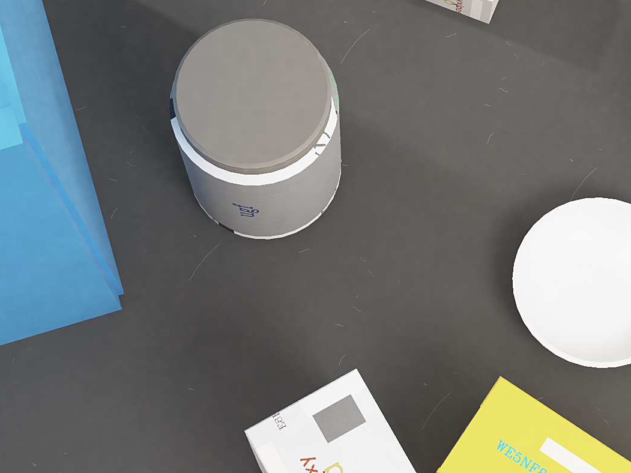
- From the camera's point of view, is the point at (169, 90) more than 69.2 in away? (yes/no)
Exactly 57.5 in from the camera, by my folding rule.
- No
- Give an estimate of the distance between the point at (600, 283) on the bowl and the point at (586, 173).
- It comes to 3.6 in.
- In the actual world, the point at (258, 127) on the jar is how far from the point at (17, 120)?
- It comes to 11 in.
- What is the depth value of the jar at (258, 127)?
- It's 49.4 in away.
